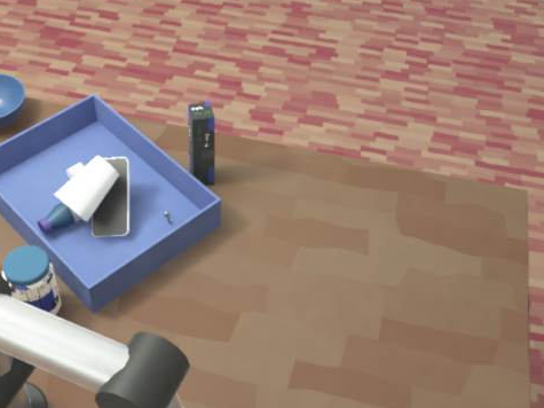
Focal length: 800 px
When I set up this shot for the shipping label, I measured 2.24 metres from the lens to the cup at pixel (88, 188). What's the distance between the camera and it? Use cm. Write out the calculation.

Depth ≈ 224.0 cm, as given
There's nothing to calculate: the depth is 224.0 cm.
